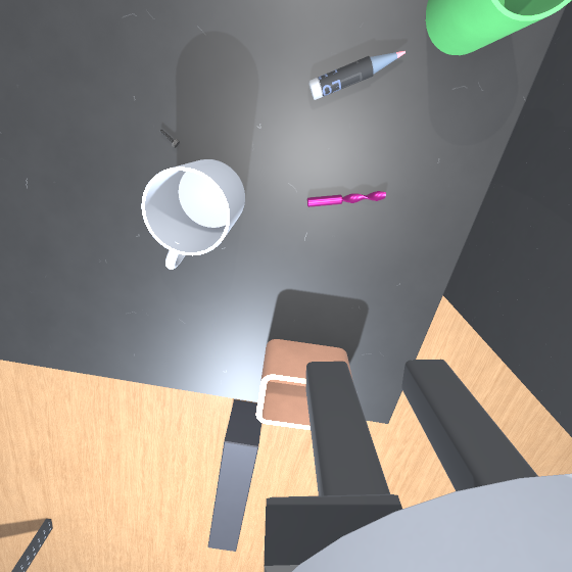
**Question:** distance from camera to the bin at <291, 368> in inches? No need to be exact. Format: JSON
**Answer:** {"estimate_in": 16}

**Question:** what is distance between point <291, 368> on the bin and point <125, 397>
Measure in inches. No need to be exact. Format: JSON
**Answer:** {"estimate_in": 54}

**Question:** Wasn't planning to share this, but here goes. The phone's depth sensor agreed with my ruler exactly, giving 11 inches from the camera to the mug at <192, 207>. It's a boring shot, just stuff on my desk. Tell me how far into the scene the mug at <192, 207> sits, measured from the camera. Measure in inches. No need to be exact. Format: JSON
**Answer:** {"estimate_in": 11}

